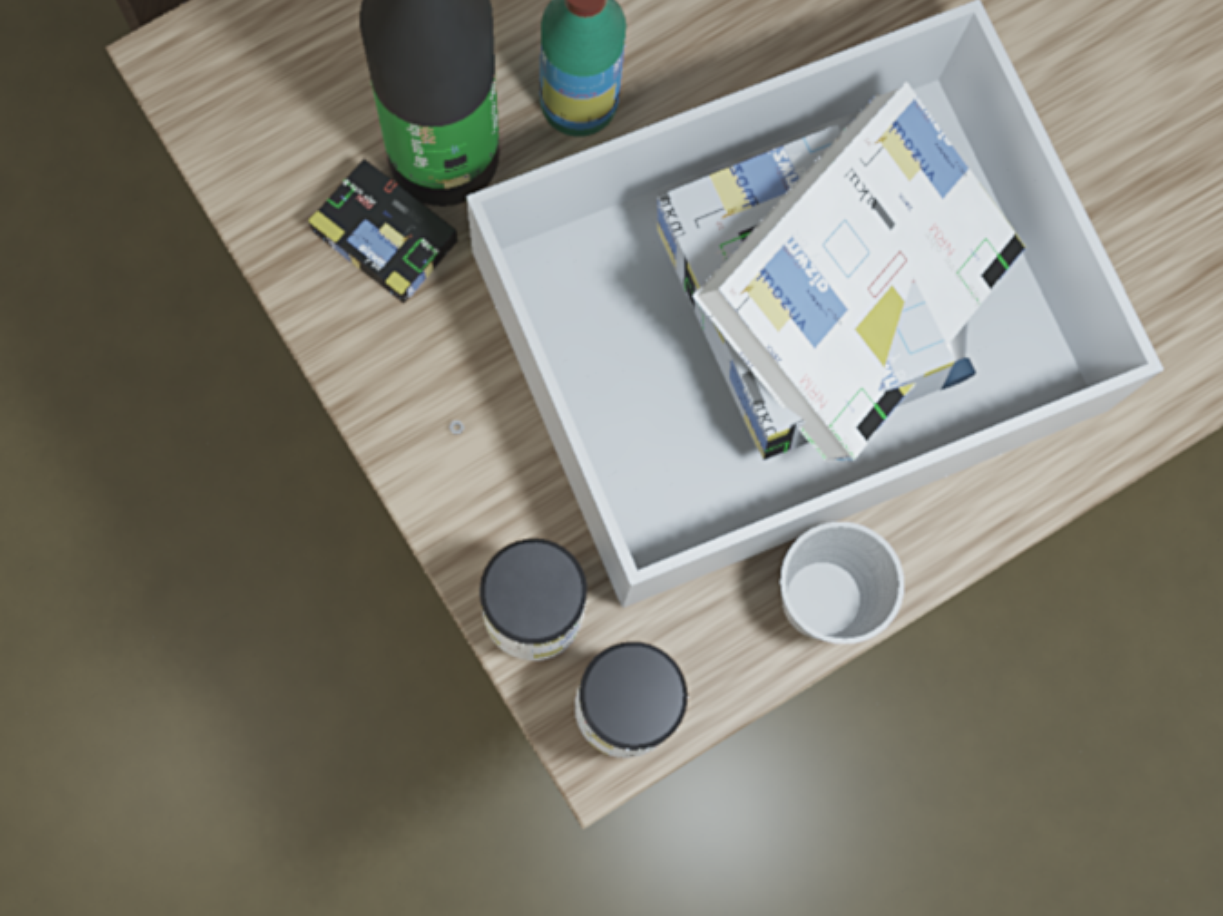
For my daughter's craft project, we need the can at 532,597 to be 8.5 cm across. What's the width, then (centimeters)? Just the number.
7
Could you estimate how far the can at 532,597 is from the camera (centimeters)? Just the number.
120
